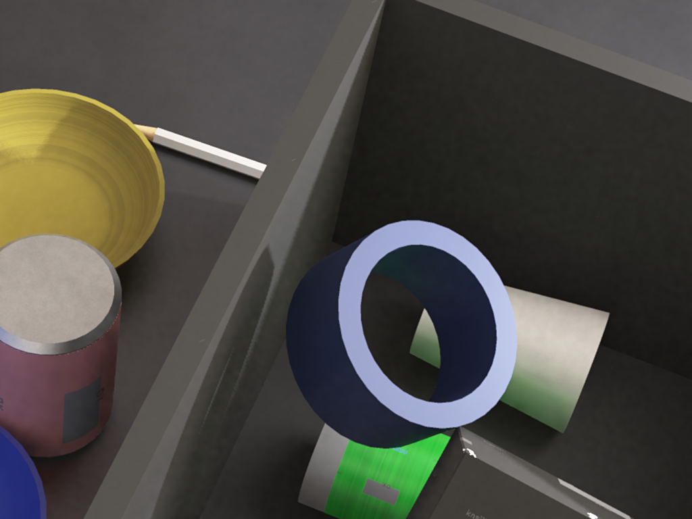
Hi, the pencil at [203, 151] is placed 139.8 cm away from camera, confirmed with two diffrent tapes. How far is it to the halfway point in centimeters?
69.9 cm
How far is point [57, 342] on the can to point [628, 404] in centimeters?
Approx. 39.1 cm
